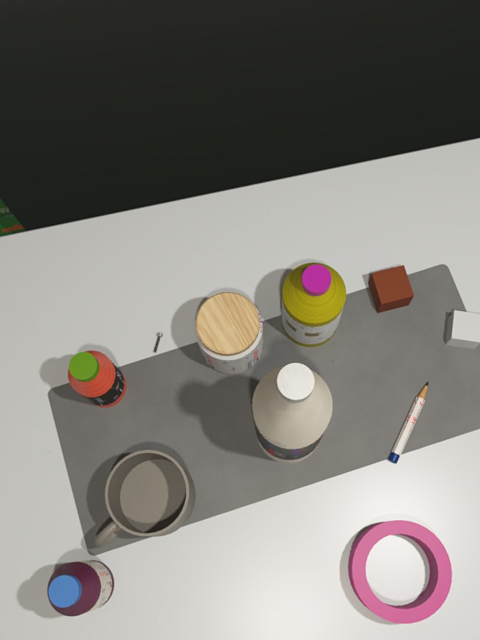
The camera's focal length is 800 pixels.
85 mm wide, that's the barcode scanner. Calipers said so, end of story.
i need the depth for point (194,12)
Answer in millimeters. Approximately 1005 mm.
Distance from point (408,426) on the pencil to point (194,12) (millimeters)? Approximately 574 mm.
